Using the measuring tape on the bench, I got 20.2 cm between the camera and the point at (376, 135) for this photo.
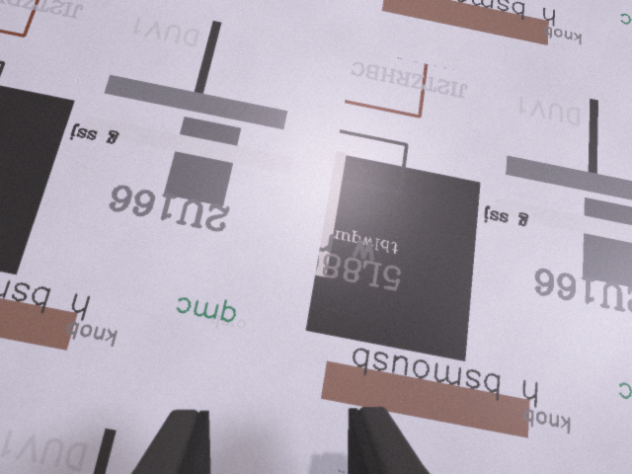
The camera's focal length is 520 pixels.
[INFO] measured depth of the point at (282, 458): 16.7 cm.
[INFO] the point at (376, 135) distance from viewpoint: 20.2 cm.
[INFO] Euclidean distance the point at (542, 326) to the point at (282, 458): 10.3 cm.
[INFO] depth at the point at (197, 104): 19.6 cm.
